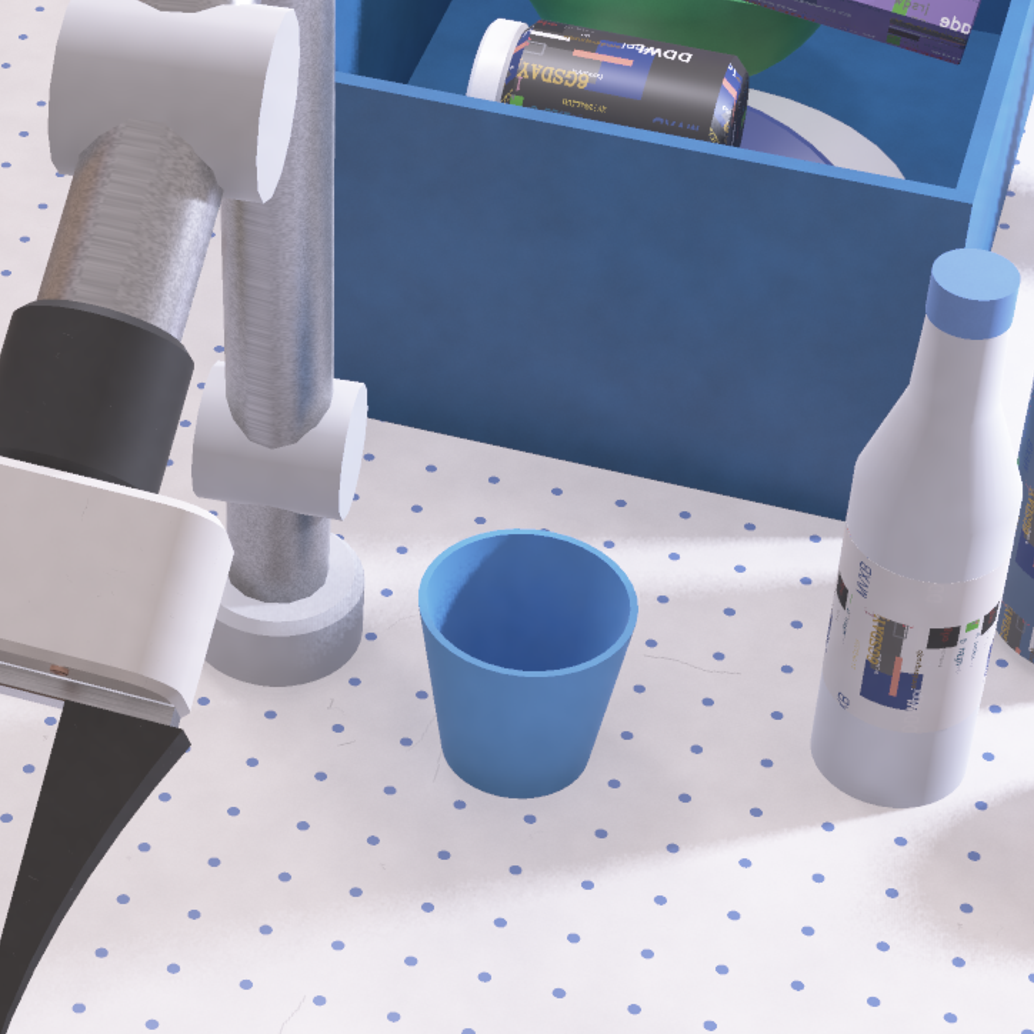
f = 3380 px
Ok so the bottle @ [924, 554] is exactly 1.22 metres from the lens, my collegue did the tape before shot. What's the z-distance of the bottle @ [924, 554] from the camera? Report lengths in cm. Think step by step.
Distance = 122.0 cm, as given
So the depth is 122.0 cm.
